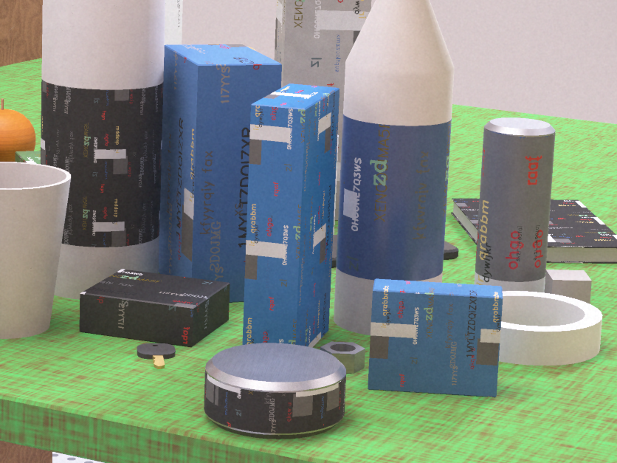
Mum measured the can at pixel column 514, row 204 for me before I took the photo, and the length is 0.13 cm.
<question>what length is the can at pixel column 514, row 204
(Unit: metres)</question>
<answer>Roughly 0.13 metres. The 0.13 cm figure must have the wrong number or unit.</answer>
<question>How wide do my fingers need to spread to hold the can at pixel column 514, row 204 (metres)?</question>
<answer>About 0.05 metres</answer>
